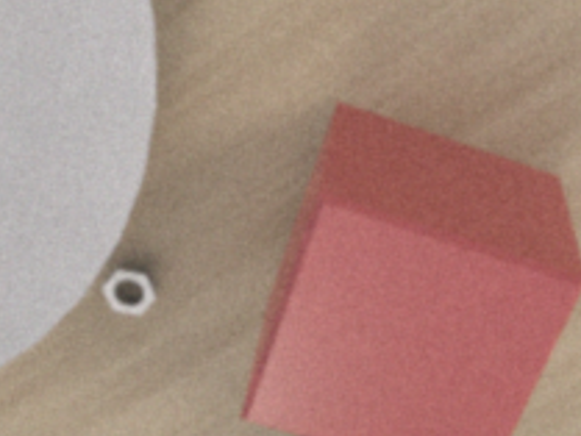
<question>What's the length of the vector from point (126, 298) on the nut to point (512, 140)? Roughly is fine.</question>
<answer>About 9 centimetres</answer>
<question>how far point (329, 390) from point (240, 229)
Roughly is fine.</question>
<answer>About 5 centimetres</answer>
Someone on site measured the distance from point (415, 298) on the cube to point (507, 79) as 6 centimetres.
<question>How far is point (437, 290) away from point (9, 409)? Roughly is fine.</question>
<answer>About 13 centimetres</answer>
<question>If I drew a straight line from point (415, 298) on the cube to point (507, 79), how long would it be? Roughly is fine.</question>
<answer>6 centimetres</answer>
